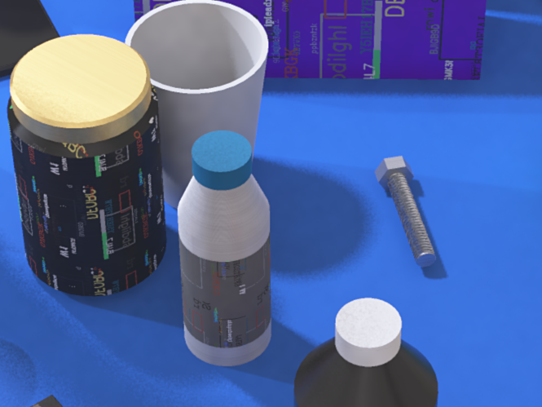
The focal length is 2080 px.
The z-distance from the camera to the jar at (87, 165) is 108.3 cm.
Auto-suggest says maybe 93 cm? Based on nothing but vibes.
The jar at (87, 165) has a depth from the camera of 108.3 cm.
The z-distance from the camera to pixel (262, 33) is 115.9 cm.
